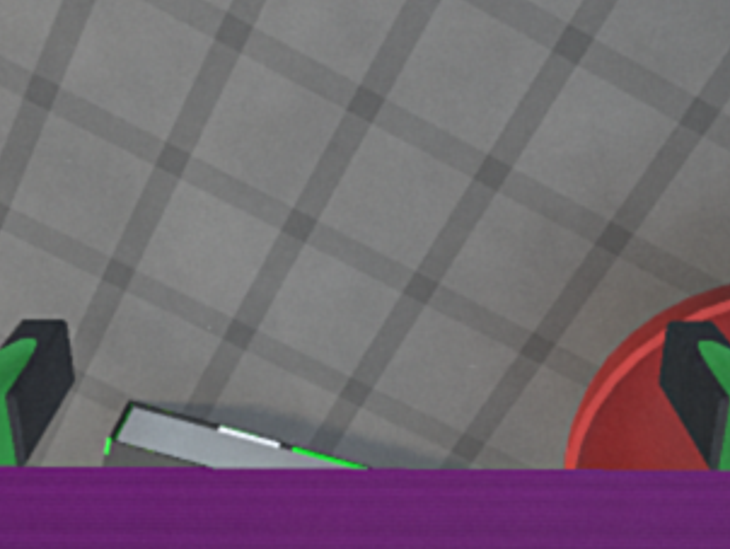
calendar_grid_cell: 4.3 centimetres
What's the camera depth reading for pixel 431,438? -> 33.4 centimetres
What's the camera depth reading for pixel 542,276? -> 30.8 centimetres
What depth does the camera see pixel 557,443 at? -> 33.3 centimetres
